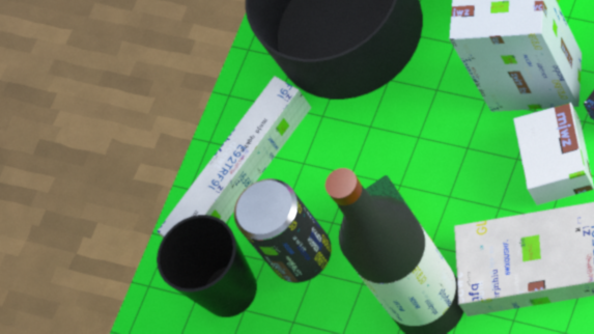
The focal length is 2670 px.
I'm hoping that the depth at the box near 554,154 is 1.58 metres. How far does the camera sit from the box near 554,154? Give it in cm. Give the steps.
True span ≈ 6.6 cm
Edge pixels: (522, 160), (585, 147)
Apparent span = sqrt((585 - 522)^2 + (160 - 147)^2) = 64 px
Depth = focal length * true span / apparent span = 2670 * 6.6 / 64 = 275.3 cm
